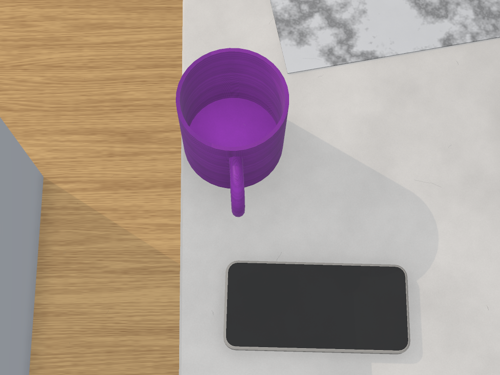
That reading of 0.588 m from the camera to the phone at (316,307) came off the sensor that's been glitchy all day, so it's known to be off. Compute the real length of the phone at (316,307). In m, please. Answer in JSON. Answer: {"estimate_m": 0.141}
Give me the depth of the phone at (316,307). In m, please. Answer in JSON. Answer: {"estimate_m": 0.578}
